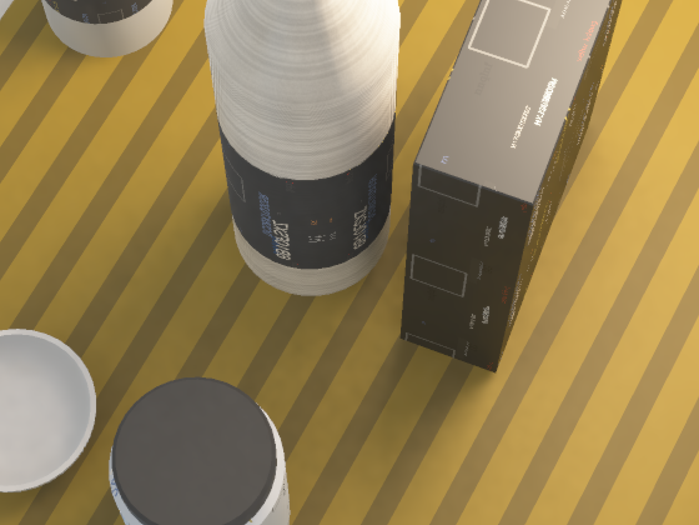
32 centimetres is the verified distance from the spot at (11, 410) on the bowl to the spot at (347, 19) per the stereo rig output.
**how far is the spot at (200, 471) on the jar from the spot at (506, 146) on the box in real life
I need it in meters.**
I get 0.206 m.

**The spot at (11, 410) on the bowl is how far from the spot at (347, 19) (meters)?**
It comes to 0.32 m.

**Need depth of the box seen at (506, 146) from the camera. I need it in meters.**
0.792 m from the camera.

